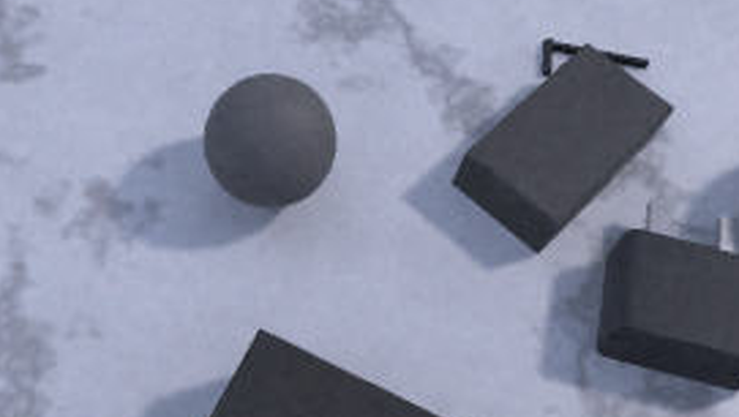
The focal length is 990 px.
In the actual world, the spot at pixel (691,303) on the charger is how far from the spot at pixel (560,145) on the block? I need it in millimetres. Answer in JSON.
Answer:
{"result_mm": 62}
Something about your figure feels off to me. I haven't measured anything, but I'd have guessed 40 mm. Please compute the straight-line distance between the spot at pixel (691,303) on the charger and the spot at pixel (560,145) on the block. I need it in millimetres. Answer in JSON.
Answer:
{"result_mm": 62}
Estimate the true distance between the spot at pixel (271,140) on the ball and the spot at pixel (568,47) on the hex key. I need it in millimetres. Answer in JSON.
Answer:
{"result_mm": 130}
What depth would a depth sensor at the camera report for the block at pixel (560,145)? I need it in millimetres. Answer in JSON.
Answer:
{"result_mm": 315}
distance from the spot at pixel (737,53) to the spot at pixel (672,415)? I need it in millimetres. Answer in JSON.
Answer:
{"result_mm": 145}
